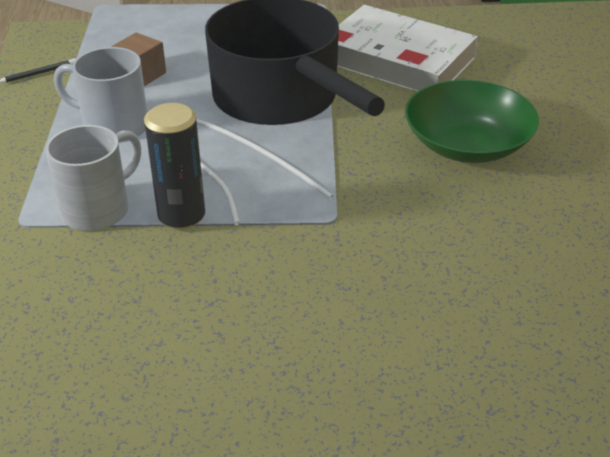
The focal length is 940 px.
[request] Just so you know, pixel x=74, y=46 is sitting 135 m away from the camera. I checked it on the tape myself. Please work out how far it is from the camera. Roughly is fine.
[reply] That 135 m doesn't fit this picture. I'd estimate 135 cm.
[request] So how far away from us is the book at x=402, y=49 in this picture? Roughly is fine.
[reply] approx. 127 cm
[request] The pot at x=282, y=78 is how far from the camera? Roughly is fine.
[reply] approx. 114 cm
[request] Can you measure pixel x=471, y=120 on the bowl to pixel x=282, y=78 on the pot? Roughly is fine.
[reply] approx. 25 cm
